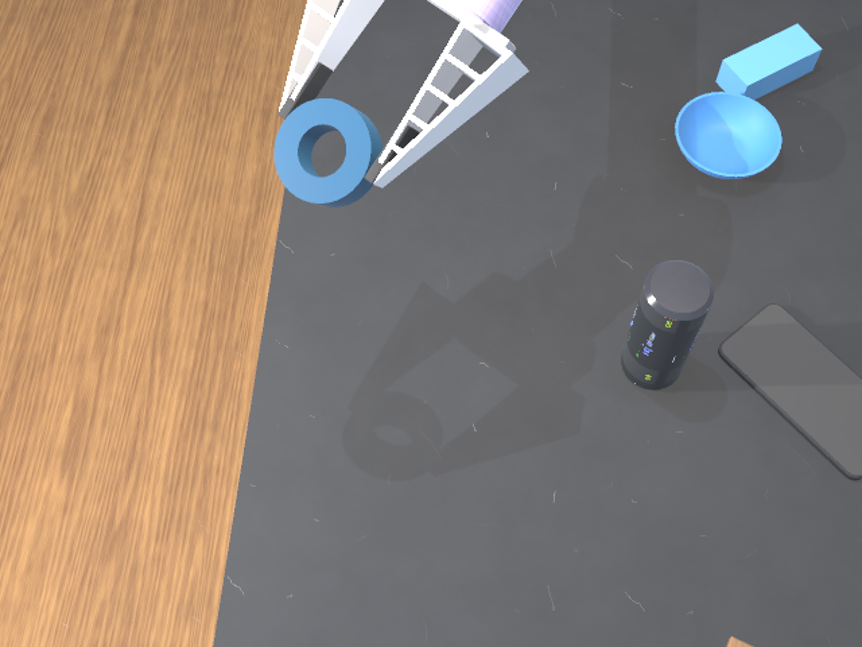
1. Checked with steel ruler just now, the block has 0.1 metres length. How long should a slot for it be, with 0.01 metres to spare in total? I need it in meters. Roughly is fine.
0.11
